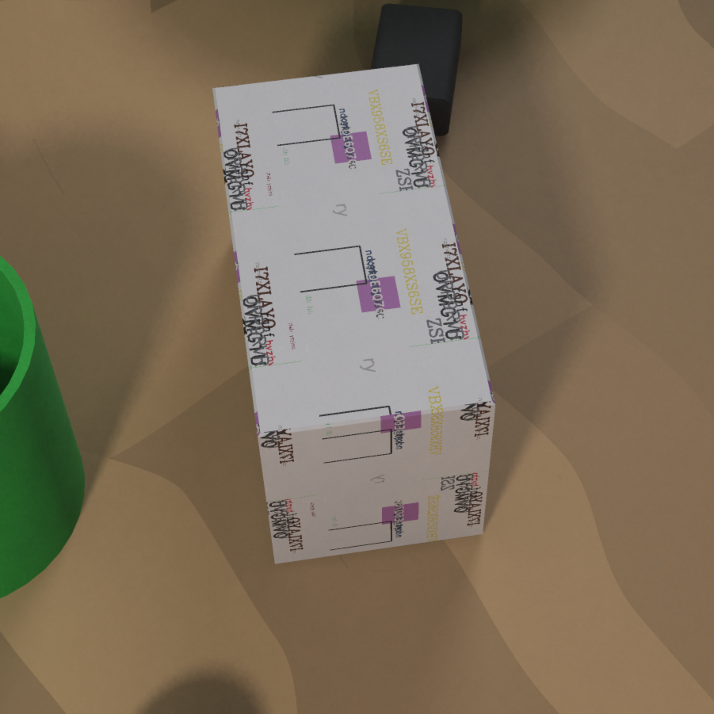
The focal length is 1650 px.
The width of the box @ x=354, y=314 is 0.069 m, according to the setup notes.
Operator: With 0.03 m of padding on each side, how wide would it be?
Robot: 0.129 m
